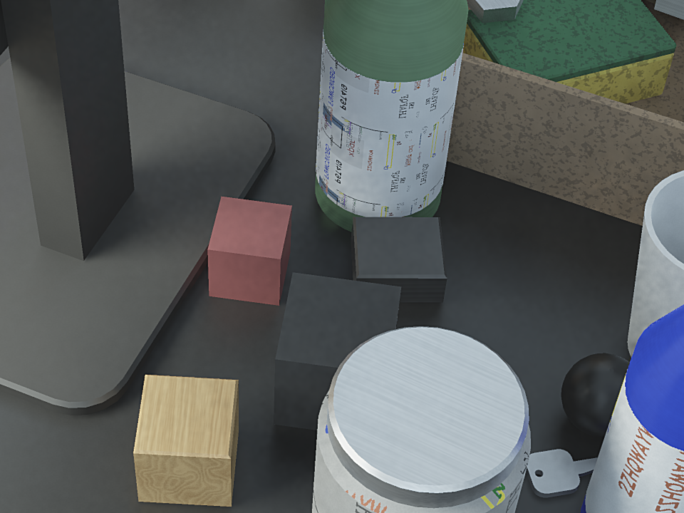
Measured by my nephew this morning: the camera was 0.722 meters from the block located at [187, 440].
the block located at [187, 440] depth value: 0.722 meters.
